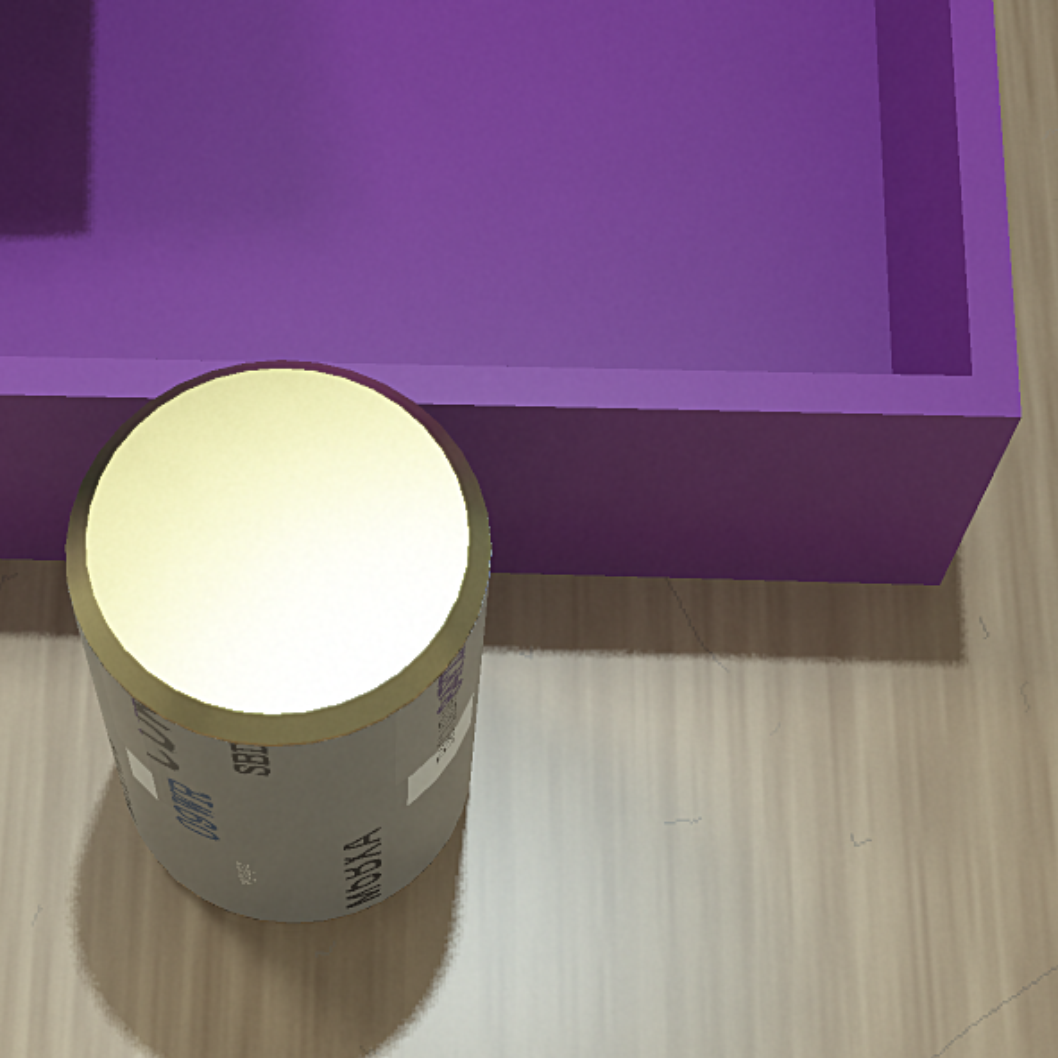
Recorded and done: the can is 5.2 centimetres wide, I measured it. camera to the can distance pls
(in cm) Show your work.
Physical size = 5.2 cm, as given
Opposite edges: (77, 622), (480, 659)
Size in pixels = √((480 - 77)² + (659 - 622)²) = 405 px
Focal length ≈ 2520 px
Depth = focal length × physical size / size in pixels = 2520 × 5.2 / 405 = 32.4 cm
